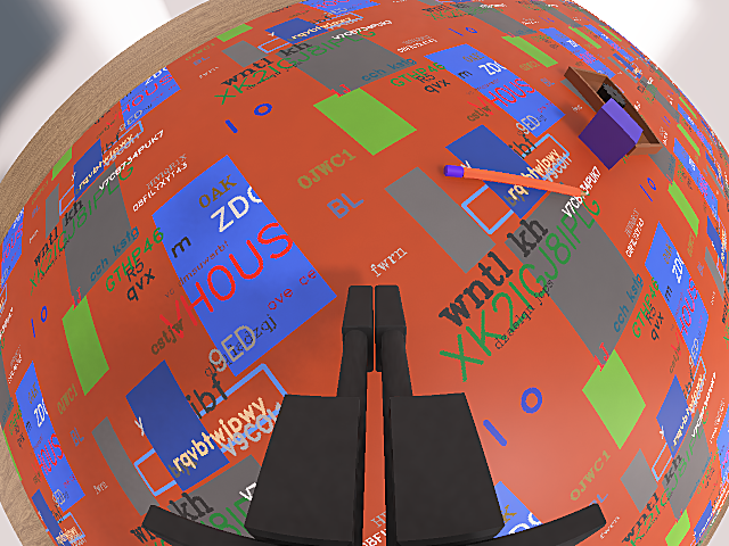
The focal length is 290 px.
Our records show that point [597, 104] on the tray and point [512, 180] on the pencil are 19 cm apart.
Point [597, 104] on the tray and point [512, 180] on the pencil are 19 cm apart.
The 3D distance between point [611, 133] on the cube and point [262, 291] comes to 27.5 cm.
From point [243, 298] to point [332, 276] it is 4.8 cm.
